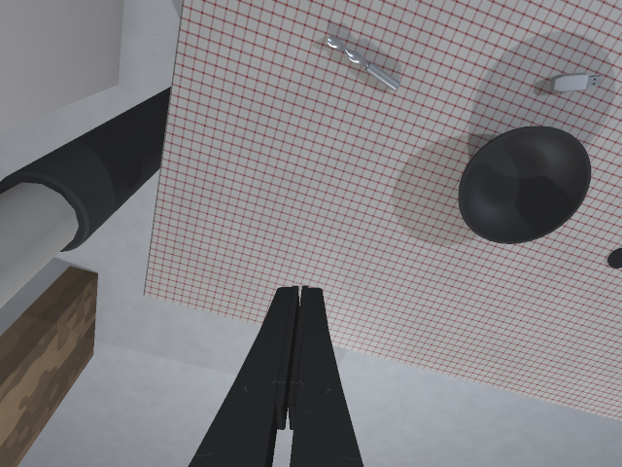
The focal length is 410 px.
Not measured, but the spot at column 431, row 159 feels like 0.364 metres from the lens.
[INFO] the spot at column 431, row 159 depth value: 0.38 metres
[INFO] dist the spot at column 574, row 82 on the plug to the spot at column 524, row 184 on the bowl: 0.096 metres
